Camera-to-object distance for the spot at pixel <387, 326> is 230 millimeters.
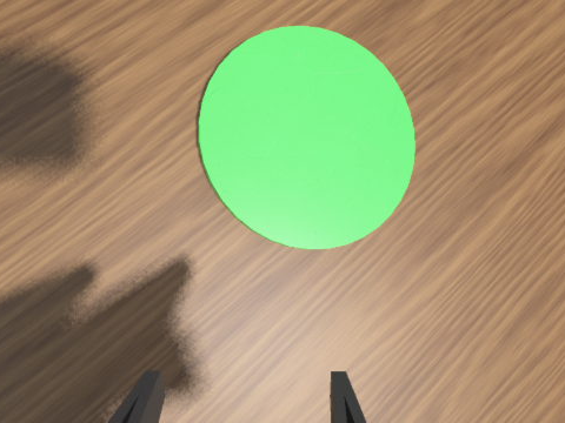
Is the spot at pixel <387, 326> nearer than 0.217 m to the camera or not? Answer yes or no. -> No.
